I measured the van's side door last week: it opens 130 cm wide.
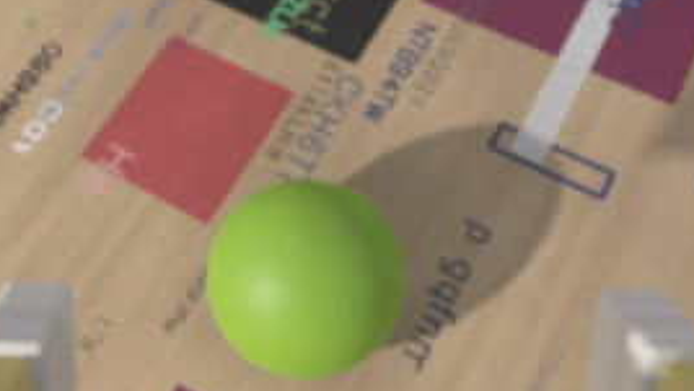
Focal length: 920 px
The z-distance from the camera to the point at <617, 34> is 25.4 cm.
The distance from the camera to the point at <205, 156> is 23.8 cm.
